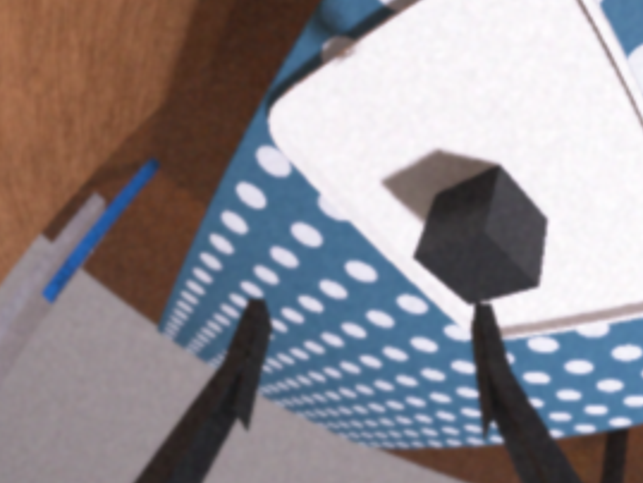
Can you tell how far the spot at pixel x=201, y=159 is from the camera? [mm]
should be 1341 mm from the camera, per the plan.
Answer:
roughly 1737 mm
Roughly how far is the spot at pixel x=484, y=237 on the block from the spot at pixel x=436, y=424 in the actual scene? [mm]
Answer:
roughly 568 mm
